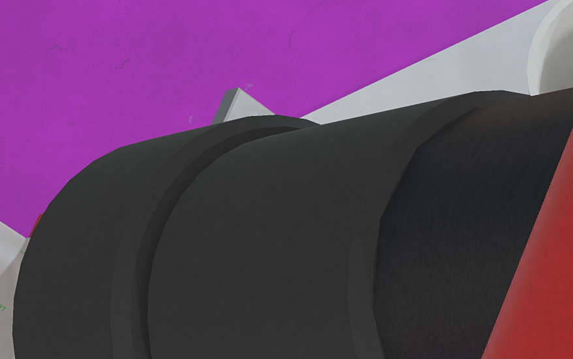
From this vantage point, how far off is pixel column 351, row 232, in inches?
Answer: 14.7
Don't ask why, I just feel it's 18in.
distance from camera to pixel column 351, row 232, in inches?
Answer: 14.7
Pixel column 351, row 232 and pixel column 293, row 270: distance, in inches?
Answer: 0.6
